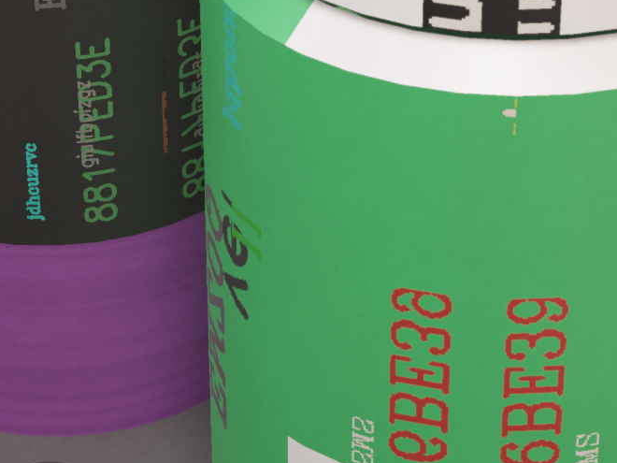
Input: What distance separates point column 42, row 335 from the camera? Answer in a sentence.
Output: Relative to the camera, point column 42, row 335 sits at a depth of 473 millimetres.
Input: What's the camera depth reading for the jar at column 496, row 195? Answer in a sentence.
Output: The camera depth at the jar at column 496, row 195 is 375 millimetres.
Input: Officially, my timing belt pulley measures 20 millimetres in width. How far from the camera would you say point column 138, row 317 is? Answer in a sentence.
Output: Point column 138, row 317 has a depth from the camera of 475 millimetres.
